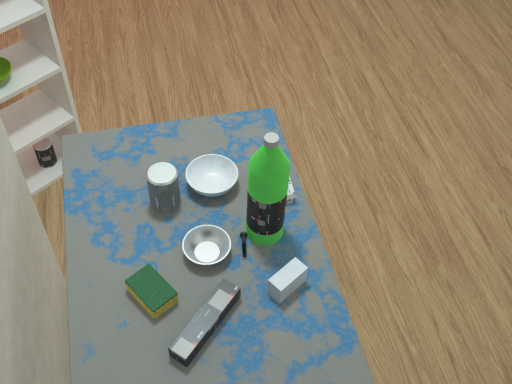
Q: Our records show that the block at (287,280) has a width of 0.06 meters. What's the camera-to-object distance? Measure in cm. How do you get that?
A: True size = 6.0 cm (given)
Opposite edges: (279, 270), (295, 289)
Size in pixels = √((295 - 279)² + (289 - 270)²) = 25 px
Focal length ≈ 600 px
Distance from the camera = focal length × true size / size in pixels = 600 × 6.0 / 25 = 144.0 cm
